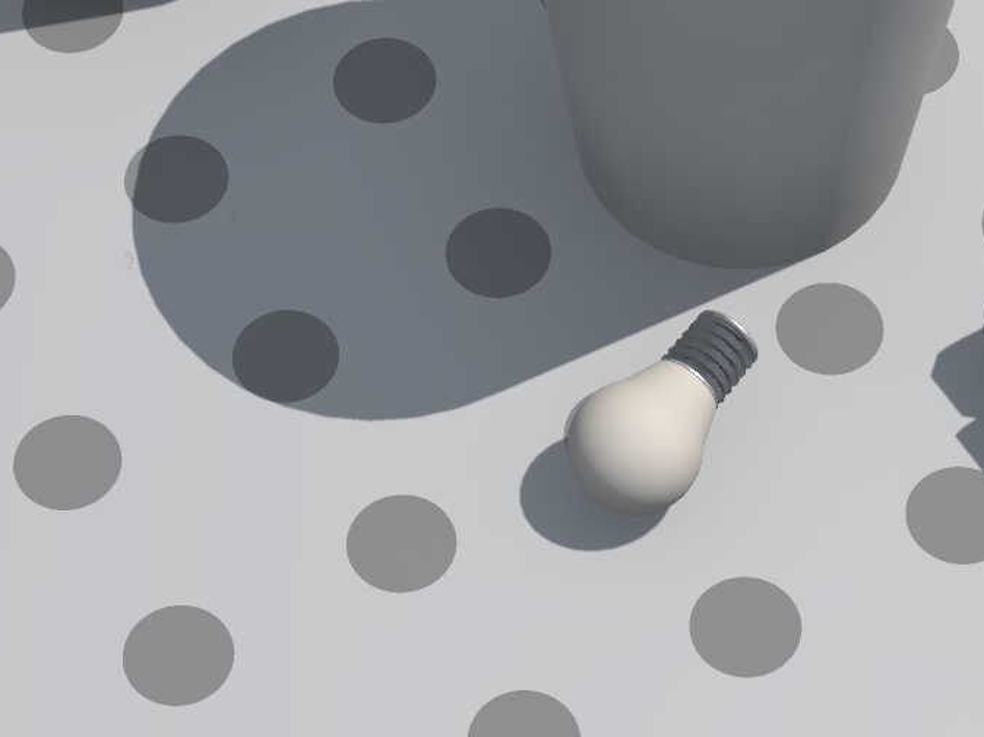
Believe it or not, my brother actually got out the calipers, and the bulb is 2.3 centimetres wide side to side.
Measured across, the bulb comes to 2.3 centimetres.
